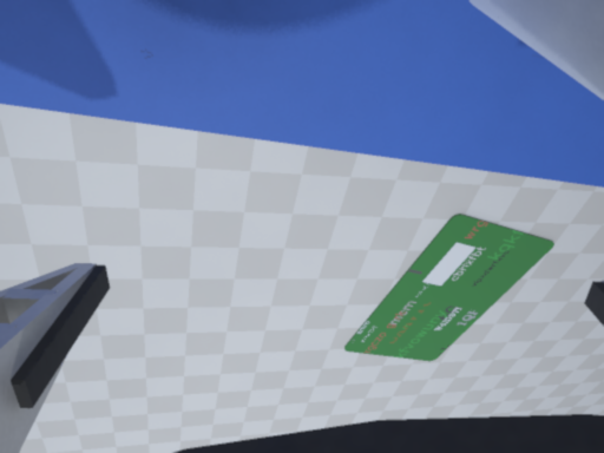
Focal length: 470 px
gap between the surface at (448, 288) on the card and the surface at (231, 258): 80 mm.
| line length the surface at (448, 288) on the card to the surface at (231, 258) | 80 mm |
